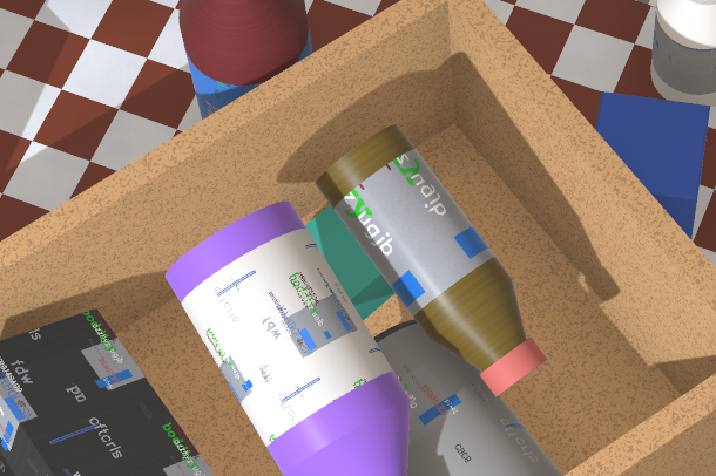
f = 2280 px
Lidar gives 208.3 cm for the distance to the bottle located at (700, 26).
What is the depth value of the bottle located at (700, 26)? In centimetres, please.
208.3
